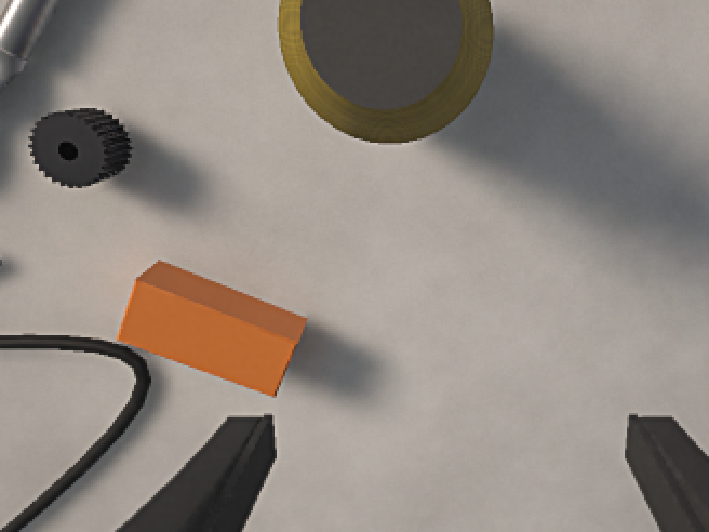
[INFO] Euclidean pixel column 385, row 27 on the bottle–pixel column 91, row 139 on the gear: 15.5 centimeters
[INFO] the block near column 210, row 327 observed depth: 26.1 centimeters
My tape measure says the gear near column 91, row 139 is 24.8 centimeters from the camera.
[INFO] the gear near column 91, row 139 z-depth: 24.8 centimeters
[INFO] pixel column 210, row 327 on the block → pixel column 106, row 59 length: 10.4 centimeters
